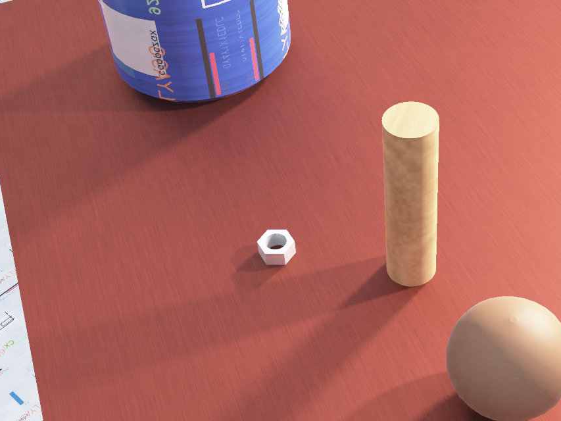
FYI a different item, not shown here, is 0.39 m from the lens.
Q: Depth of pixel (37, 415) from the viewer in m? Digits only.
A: 2.07
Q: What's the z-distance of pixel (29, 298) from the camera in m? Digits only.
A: 0.39
